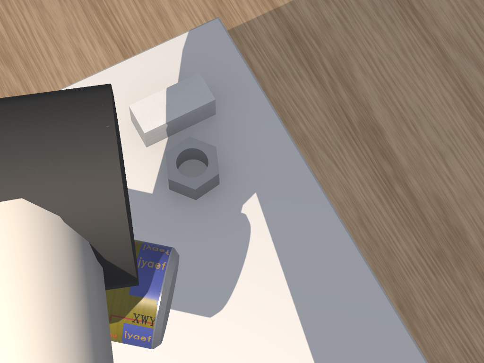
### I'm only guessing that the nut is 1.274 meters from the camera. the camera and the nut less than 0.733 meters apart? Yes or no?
No

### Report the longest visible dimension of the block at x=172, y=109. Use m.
0.064

